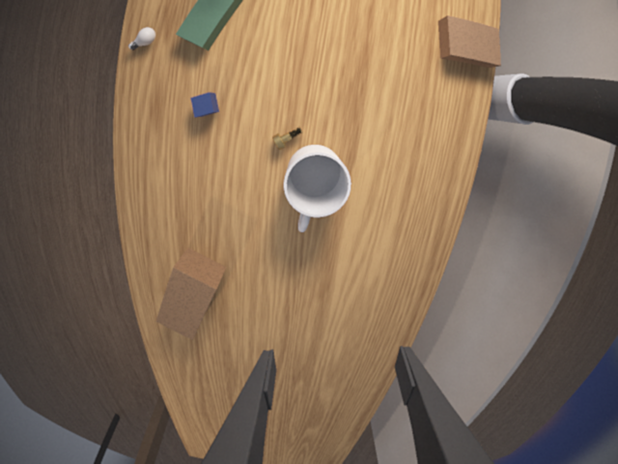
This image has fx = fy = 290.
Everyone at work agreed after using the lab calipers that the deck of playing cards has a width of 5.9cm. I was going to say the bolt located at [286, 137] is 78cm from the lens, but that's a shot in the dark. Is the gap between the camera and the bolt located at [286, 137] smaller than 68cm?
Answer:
Yes.
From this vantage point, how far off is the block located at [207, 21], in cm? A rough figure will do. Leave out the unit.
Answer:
30
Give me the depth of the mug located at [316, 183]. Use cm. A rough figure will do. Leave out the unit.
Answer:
42
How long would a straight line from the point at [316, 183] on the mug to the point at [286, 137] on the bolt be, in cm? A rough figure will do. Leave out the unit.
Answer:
8
